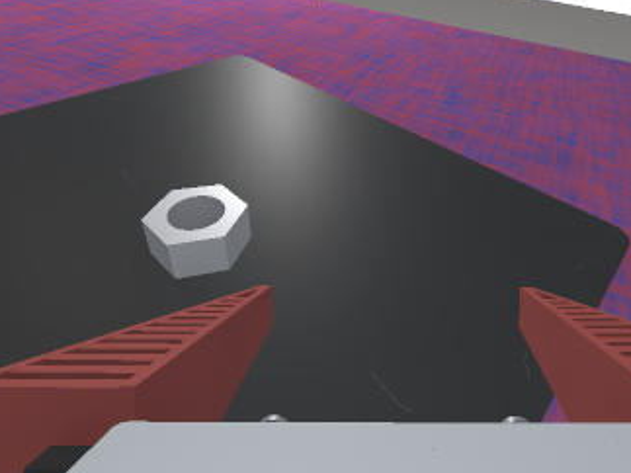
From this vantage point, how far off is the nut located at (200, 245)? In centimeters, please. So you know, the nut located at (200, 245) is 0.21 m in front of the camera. 21 centimeters
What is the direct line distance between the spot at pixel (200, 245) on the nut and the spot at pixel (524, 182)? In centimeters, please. 19.6 centimeters
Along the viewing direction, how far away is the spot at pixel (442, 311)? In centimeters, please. 20 centimeters
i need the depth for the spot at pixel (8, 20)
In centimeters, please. 48.1 centimeters
